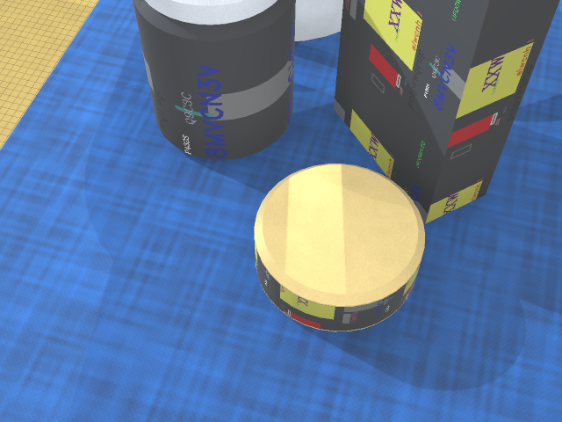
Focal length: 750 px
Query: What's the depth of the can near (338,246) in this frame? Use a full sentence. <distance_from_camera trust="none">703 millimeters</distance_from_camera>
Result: The can near (338,246) has a depth from the camera of 363 millimeters.
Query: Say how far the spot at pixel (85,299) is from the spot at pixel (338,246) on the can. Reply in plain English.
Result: Straight-line distance, the spot at pixel (338,246) on the can to the spot at pixel (85,299): 133 millimeters.
